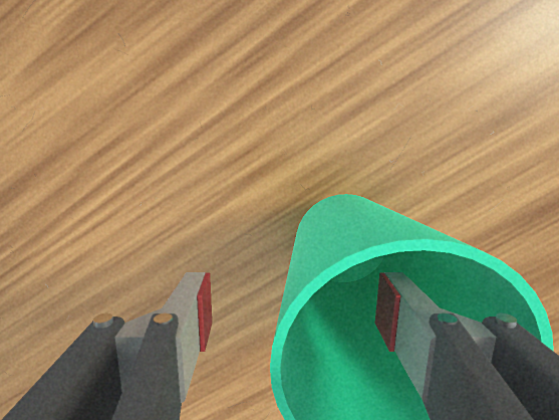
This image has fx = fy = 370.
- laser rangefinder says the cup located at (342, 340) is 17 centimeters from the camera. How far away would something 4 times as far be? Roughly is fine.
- 68 centimeters
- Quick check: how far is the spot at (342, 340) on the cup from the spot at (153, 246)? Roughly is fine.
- around 12 centimeters
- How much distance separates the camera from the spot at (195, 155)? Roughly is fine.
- around 21 centimeters
